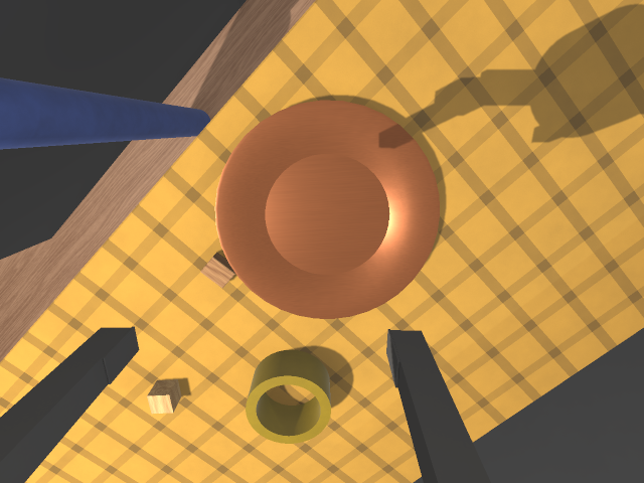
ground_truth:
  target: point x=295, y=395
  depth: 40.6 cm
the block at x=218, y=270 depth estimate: 33.8 cm.
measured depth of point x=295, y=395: 40.6 cm.
